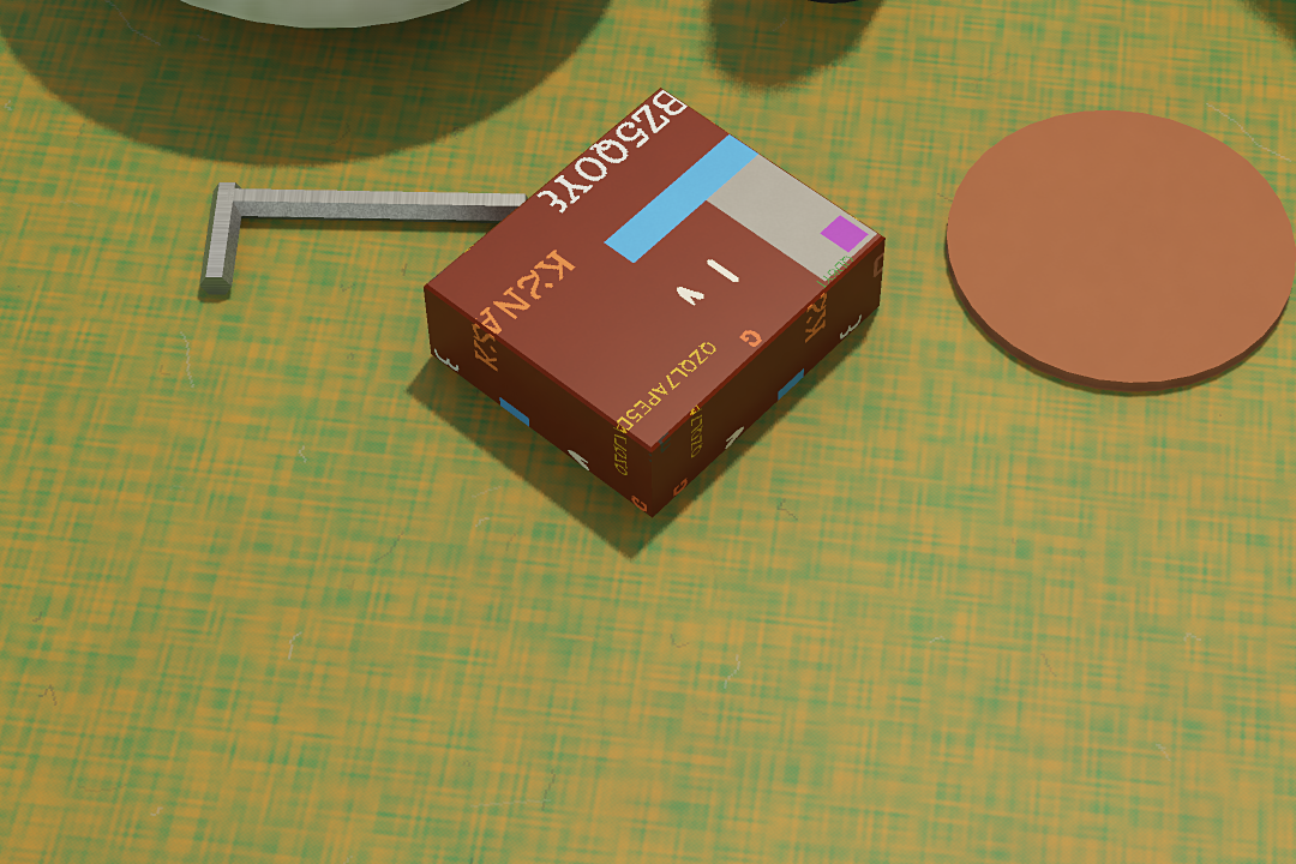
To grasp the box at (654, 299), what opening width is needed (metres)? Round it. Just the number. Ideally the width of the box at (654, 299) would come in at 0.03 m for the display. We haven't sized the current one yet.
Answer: 0.09
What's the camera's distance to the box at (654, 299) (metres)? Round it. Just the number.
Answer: 0.72
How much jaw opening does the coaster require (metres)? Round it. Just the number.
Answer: 0.09
